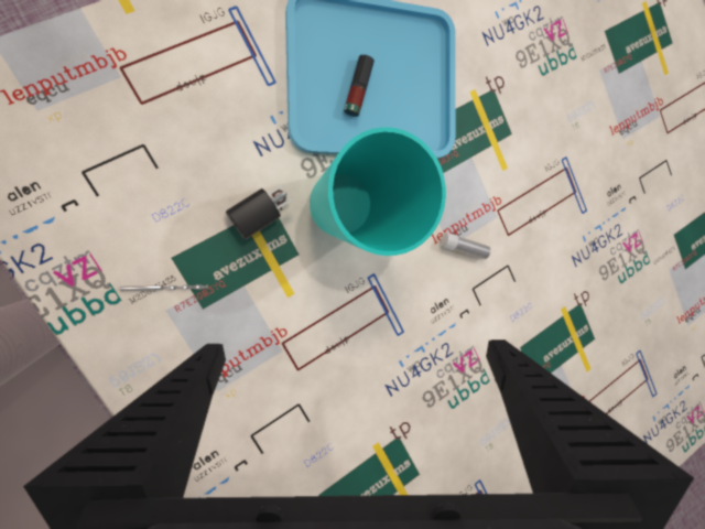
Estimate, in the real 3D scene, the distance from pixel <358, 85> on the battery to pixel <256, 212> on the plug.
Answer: 141 millimeters
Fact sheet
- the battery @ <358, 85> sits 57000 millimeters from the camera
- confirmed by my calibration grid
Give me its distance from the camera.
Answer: Roughly 366 millimeters. The 57000 millimeters figure must have the wrong number or unit.
